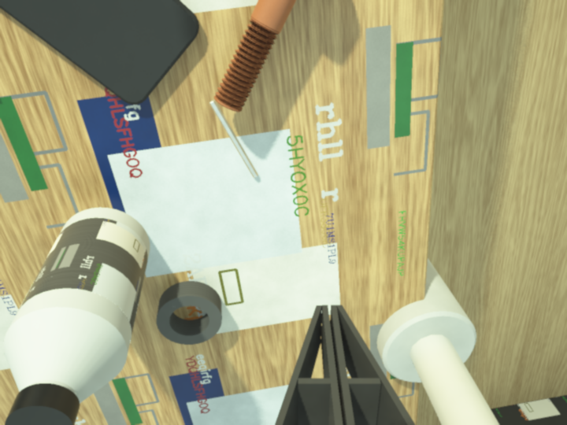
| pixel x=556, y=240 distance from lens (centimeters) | 135.2 |
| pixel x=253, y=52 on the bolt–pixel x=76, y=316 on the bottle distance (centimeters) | 17.7 |
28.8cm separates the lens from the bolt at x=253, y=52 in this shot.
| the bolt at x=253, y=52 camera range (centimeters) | 28.8 |
